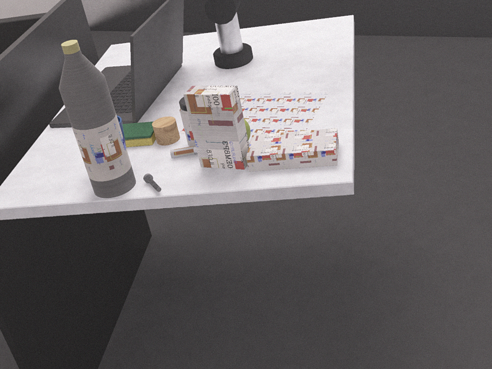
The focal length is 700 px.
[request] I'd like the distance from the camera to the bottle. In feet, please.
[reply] The depth is 4.3 feet.
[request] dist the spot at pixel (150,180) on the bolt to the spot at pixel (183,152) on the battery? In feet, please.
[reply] They're about 0.4 feet apart.
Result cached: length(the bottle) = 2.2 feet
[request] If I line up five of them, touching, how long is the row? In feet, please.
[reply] Going by the figure you gave, it's 11 feet.
